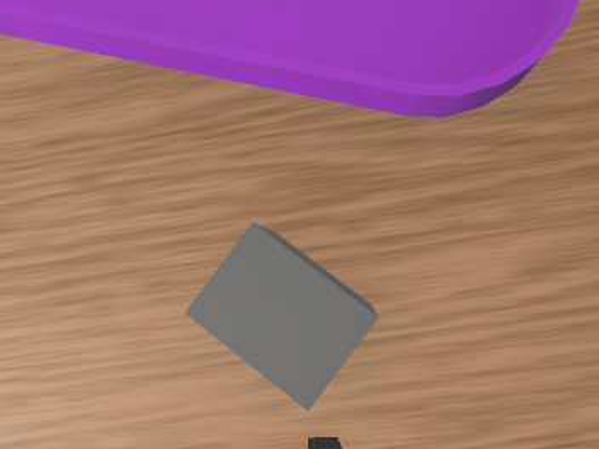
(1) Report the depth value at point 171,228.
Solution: Around 17.6cm.
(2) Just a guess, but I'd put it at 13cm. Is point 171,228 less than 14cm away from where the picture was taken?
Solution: No.
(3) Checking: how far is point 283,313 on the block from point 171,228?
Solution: Around 6.4cm.
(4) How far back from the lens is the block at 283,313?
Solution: Around 12.8cm.
